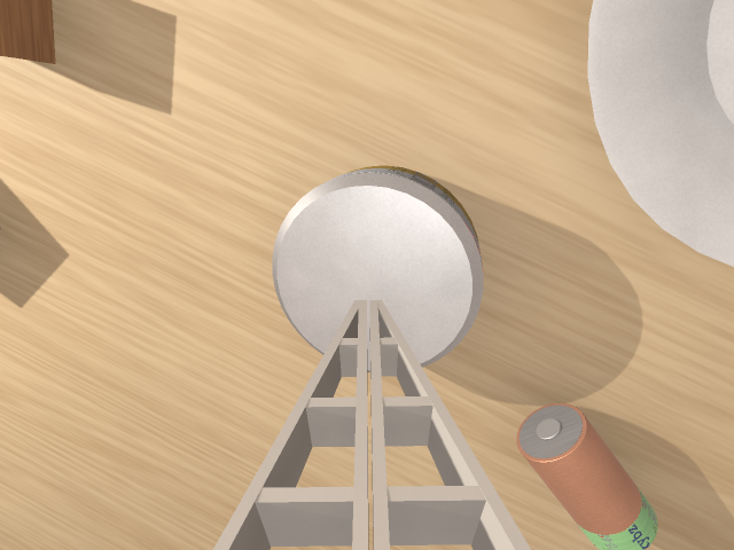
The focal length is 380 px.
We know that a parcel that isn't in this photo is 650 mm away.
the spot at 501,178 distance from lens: 156 mm.
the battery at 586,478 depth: 160 mm.
